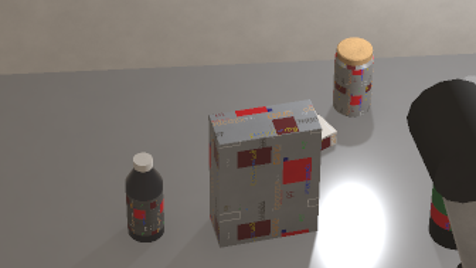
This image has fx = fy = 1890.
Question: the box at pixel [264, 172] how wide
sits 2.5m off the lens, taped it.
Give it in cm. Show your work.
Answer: Distance ~ 250.0 cm, as given
Edges: (210, 182), (319, 164)
Size in the image = sqrt((319 - 210)**2 + (182 - 164)**2) = 110 px
Real size = distance * size in the image / focal length = 250.0 * 110 / 1890 = 14.6 cm
